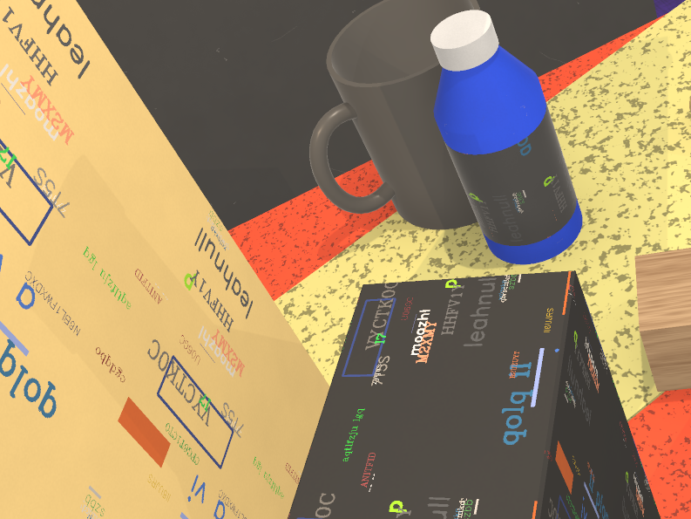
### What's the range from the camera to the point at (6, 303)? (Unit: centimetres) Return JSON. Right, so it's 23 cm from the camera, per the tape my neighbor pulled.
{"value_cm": 23}

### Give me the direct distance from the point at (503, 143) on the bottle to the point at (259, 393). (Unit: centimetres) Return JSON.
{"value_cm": 15.1}

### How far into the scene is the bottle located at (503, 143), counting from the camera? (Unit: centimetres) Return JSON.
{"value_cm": 40.3}

